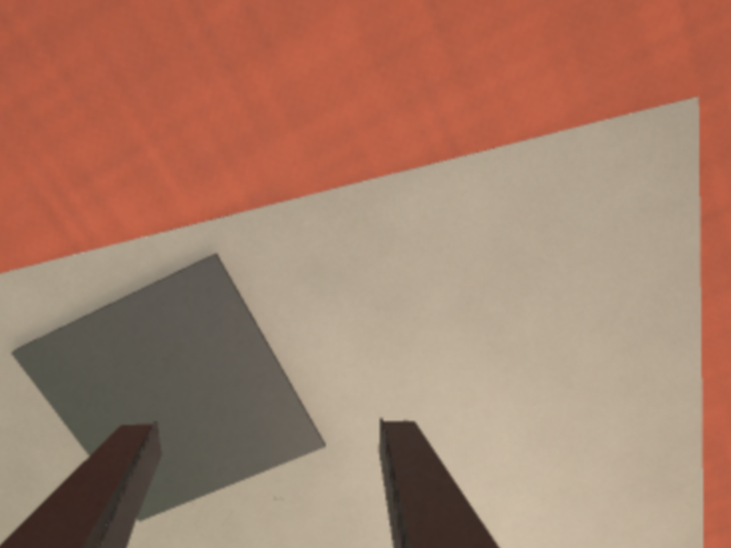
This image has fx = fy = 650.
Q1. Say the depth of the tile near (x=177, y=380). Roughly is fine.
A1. around 0.2 meters

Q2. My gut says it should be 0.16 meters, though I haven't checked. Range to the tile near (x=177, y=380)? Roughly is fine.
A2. around 0.2 meters

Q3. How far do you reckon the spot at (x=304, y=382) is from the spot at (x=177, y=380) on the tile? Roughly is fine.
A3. around 0.04 meters

